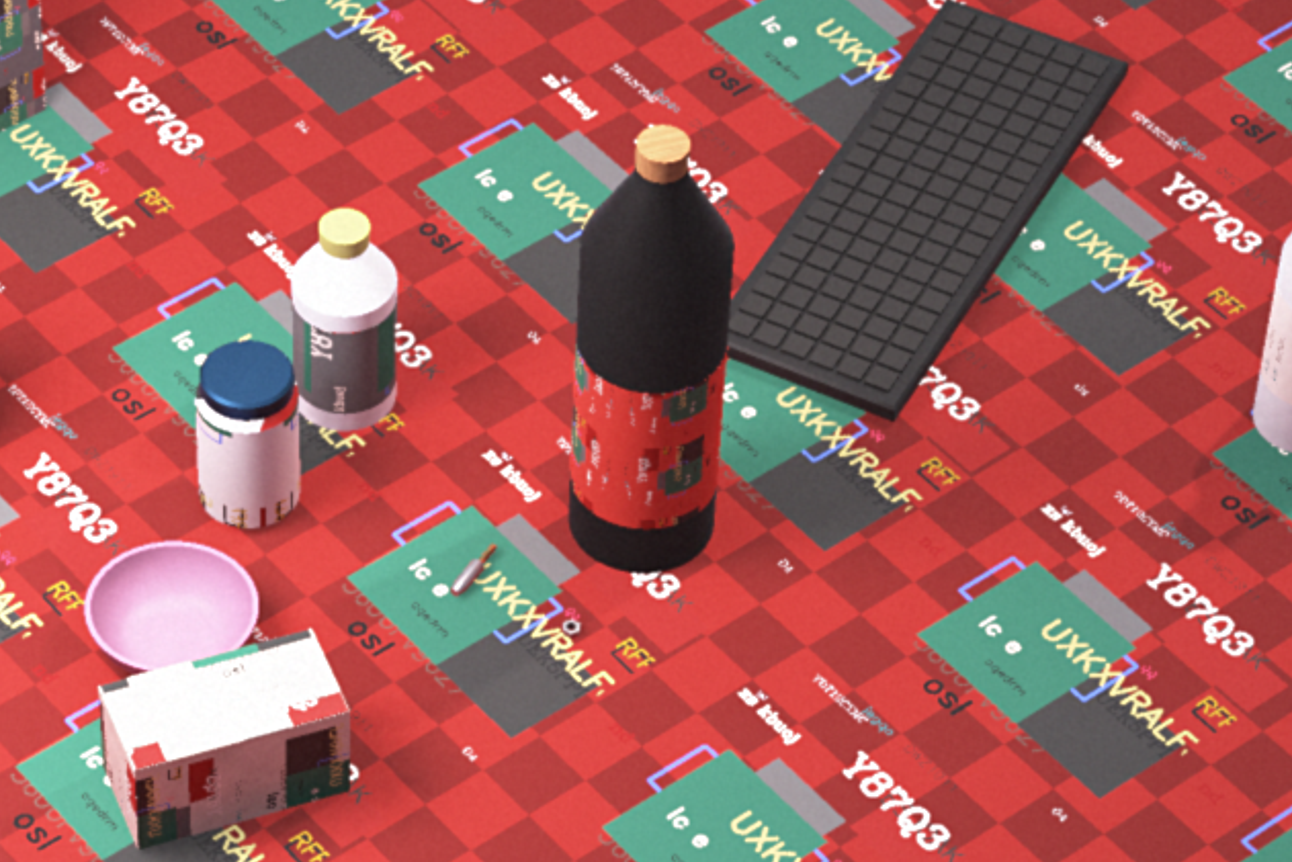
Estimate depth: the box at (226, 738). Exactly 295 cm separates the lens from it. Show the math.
Distance: about 295.0 cm (your figure)
Answer: 295.0 cm
